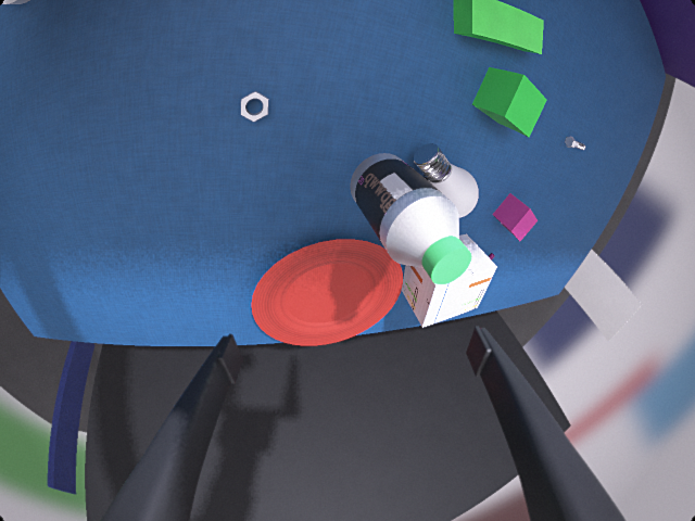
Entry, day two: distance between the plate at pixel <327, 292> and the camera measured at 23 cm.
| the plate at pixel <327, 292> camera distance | 23 cm |
